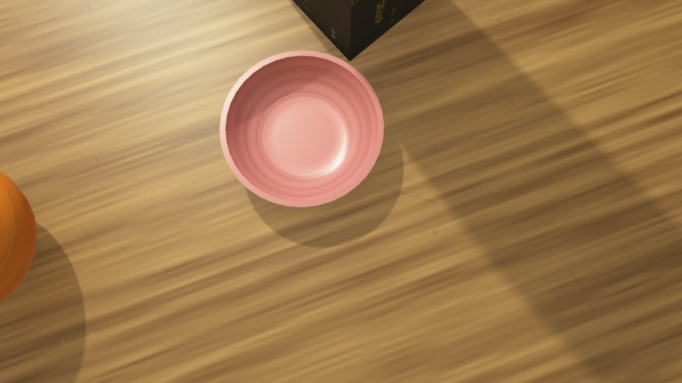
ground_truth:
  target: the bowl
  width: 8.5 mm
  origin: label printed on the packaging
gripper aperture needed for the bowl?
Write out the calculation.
8.5 mm can't be right, so I'll go by the picture.
Distance from the camera ≈ 32.3 cm
Edges: (219, 128), (383, 128)
Size in pixels = 383 - 219 = 164 px
Focal length ≈ 620 px
Actual size = distance from the camera · size in pixels / focal length = 32.3 · 164 / 620 = 8.5 cm
